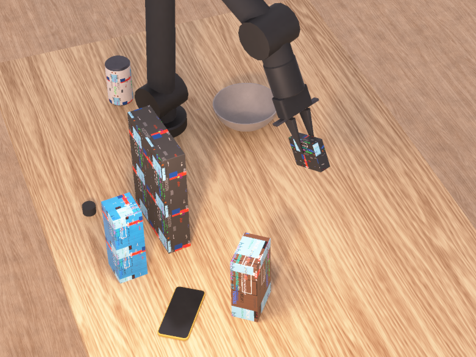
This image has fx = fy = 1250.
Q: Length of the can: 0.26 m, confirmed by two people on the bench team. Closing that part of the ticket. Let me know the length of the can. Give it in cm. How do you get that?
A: True size = 26.0 cm (from the question)
No estimate is needed, so the answer is 26.0 cm.
